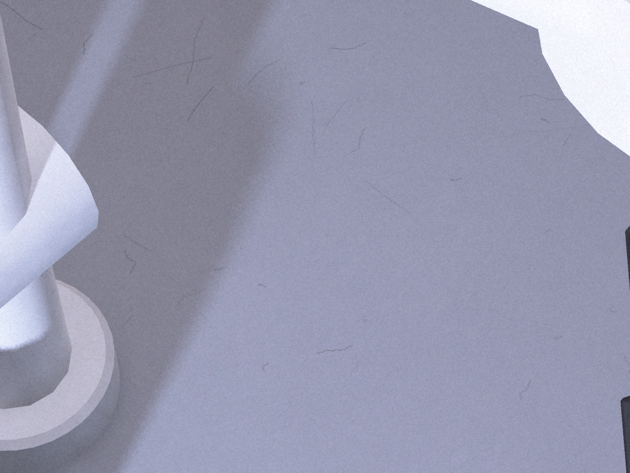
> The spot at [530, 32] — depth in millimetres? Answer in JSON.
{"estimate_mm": 1301}
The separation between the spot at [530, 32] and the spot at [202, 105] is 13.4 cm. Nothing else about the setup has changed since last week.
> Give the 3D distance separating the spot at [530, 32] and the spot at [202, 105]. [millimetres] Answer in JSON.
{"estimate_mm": 134}
